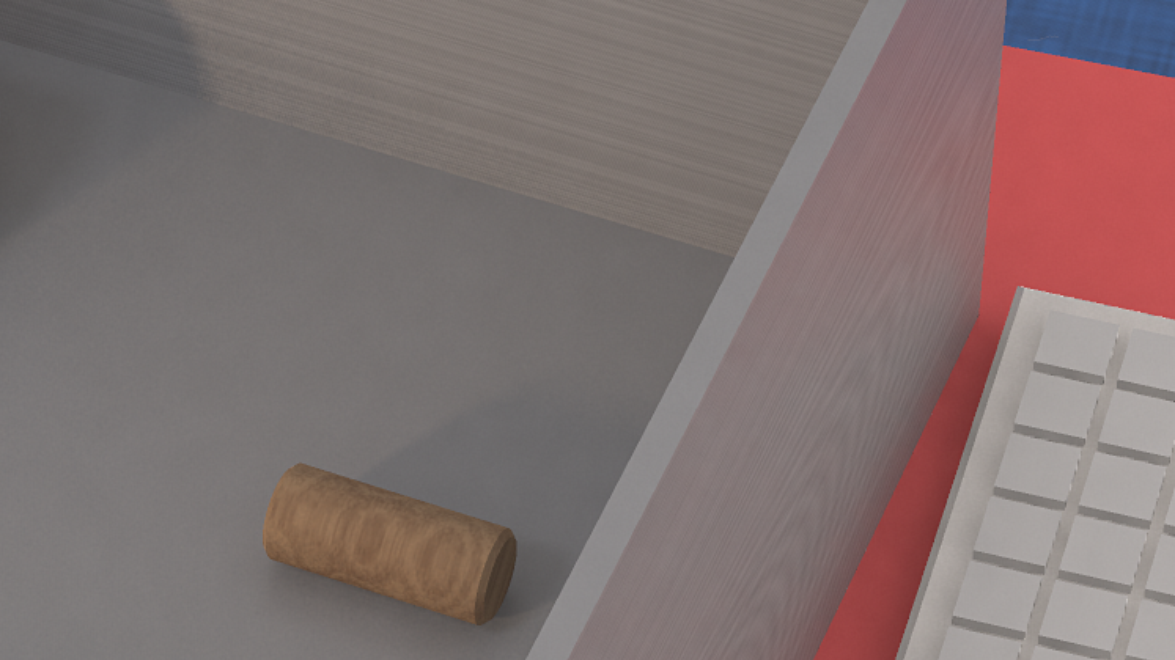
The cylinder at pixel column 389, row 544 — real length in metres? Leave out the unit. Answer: 0.05
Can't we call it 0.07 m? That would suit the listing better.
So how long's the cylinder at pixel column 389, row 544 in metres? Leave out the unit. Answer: 0.05
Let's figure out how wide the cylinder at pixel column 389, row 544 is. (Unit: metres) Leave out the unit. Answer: 0.02
